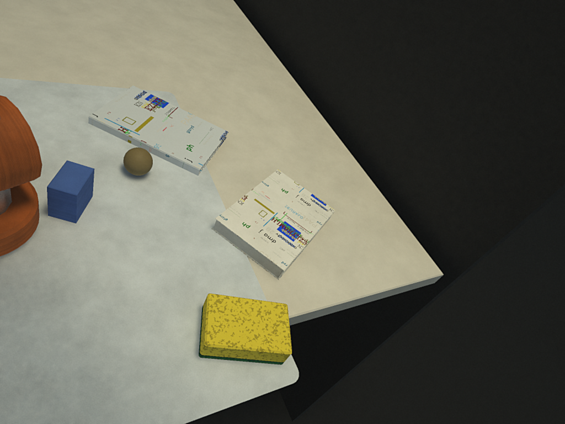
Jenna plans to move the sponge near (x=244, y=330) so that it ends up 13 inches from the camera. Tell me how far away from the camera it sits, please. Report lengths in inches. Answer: 17.3 inches
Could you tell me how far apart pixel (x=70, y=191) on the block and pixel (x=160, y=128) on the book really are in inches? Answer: 9 inches
